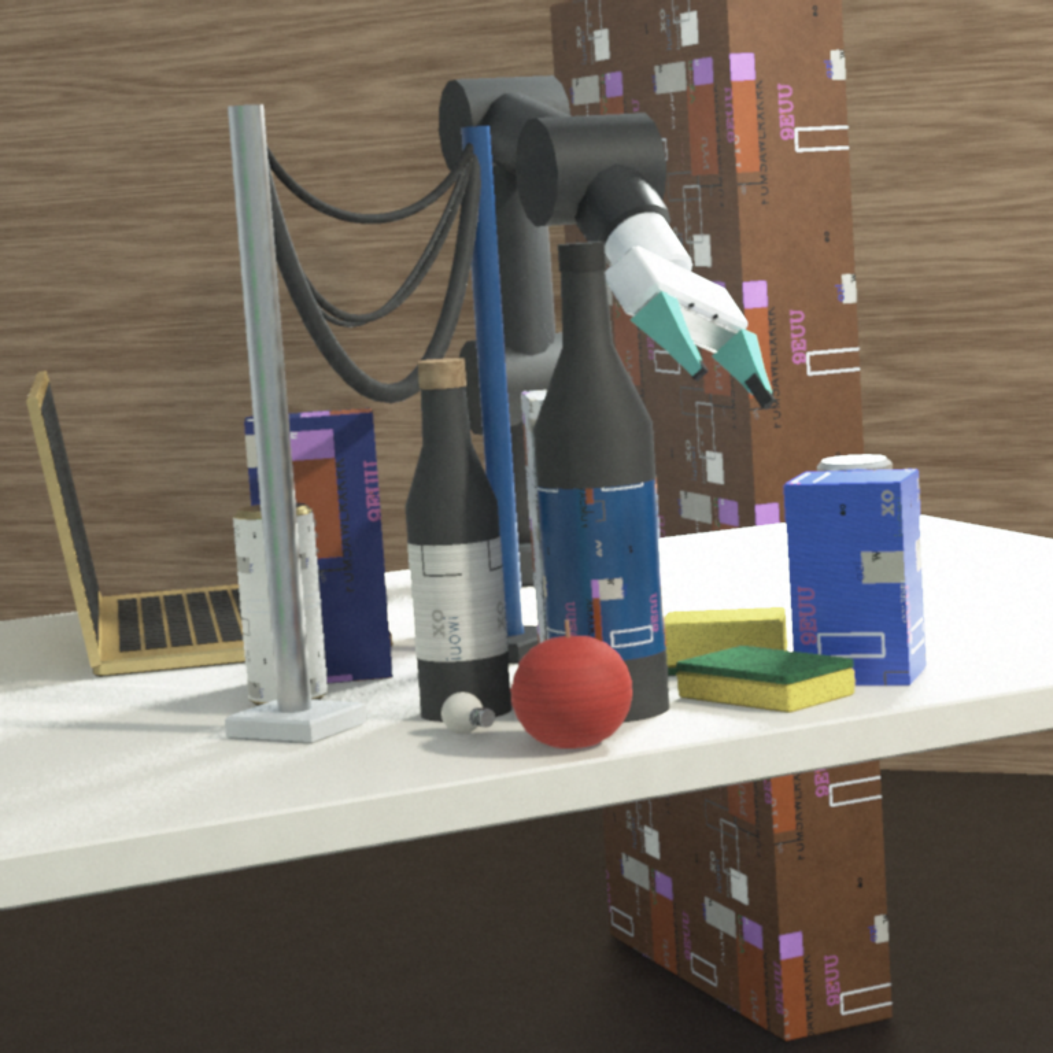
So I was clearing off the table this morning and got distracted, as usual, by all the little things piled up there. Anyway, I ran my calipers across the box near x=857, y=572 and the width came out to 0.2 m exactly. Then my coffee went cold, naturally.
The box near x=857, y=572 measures 0.2 m across.
